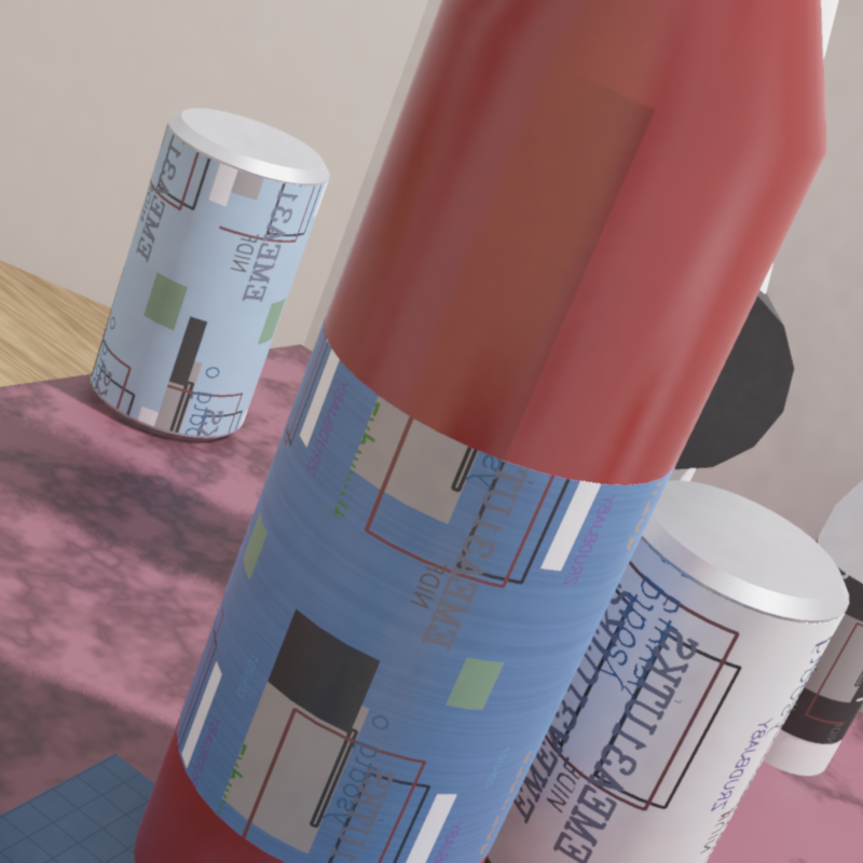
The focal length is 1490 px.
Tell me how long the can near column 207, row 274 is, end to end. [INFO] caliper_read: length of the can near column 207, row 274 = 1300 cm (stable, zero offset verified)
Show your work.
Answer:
1300 cm can't be right, so I'll go by the picture.
Depth ≈ 60.0 cm
Opposite edges: (154, 433), (257, 122)
Span in pixels = √((257 − 154)² + (433 − 122)²) = 328 px
True span = depth × span in pixels / focal length = 60.0 × 328 / 1490 = 13.2 cm
